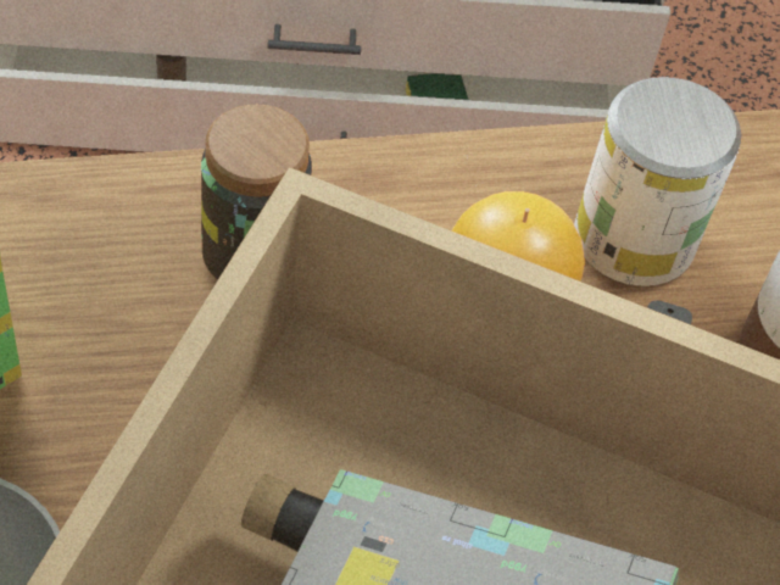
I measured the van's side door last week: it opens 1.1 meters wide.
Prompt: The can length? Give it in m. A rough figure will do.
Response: The span of the can along its longest direction is 0.13 meters.

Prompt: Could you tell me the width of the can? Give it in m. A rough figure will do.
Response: In reality, the can is 0.07 meters wide.

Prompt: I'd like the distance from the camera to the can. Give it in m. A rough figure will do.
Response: The can sits 0.87 meters from the camera.

